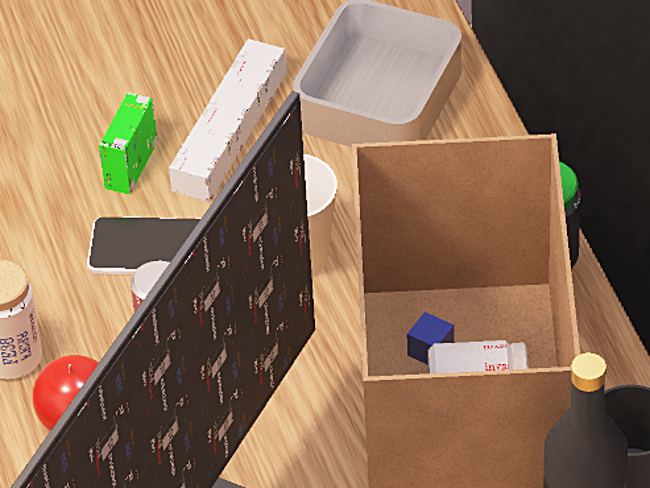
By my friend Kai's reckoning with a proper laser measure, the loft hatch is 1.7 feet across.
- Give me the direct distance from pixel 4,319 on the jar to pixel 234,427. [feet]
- Around 0.9 feet, point to point.
